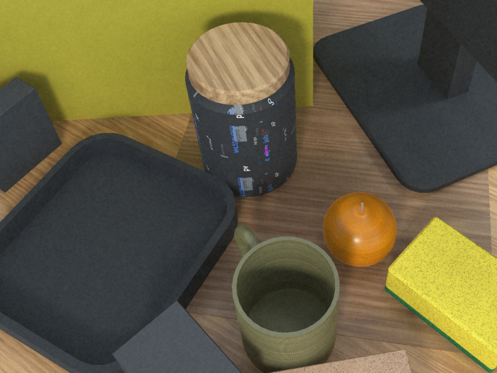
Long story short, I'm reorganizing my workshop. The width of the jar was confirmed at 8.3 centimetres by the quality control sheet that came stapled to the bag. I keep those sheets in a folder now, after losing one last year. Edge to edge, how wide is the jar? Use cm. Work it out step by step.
Actual size ≈ 8.3 cm (as stated)
There's nothing to calculate: the width is 8.3 cm.
